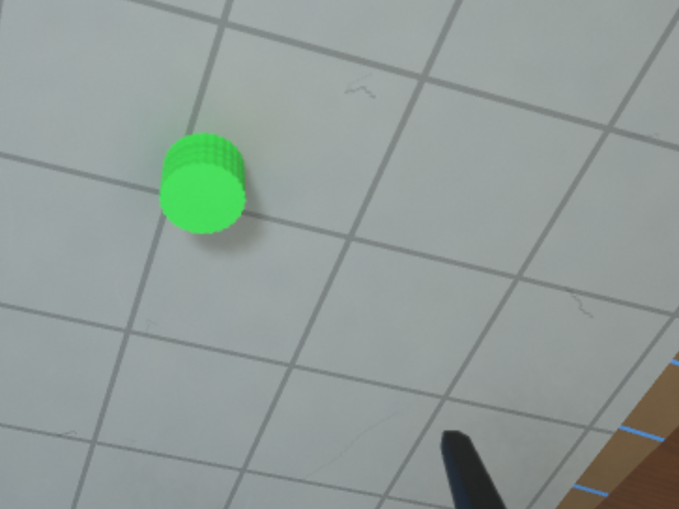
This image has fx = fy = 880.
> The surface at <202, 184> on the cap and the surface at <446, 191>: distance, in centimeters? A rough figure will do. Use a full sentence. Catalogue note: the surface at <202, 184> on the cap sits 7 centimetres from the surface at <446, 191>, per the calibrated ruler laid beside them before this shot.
Between the surface at <202, 184> on the cap and the surface at <446, 191>, the distance is 7 centimetres.
